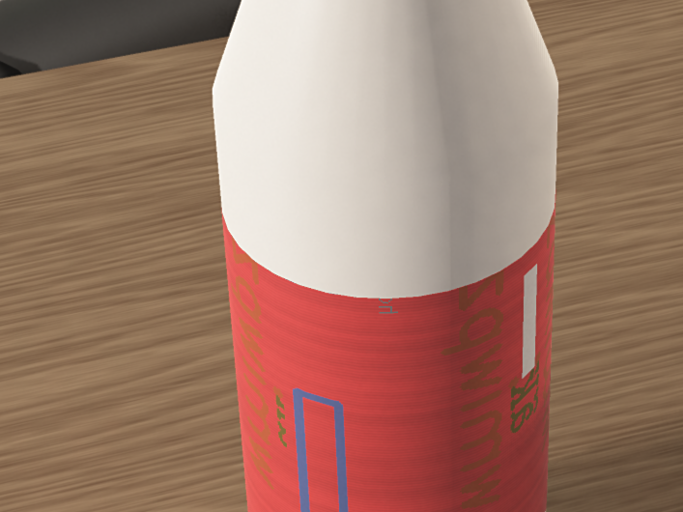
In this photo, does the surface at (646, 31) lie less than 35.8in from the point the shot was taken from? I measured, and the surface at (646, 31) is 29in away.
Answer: yes
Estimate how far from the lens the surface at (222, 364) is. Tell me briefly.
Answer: It's 23.9in away.
